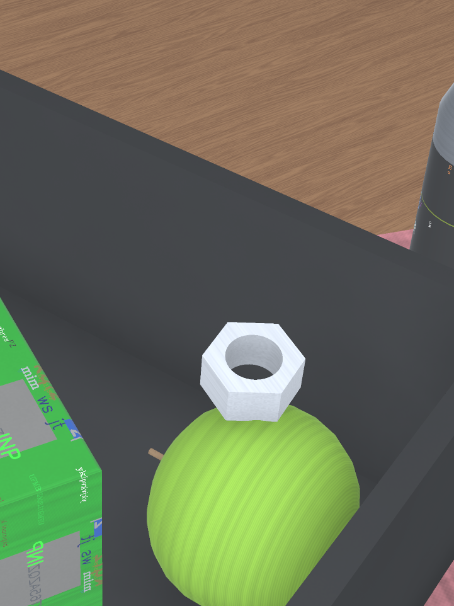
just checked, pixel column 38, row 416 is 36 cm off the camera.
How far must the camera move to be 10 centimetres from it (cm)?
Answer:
26 centimetres.
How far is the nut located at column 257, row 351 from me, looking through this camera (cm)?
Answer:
About 51.8 centimetres.
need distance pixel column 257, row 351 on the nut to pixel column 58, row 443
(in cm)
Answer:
About 17.6 centimetres.
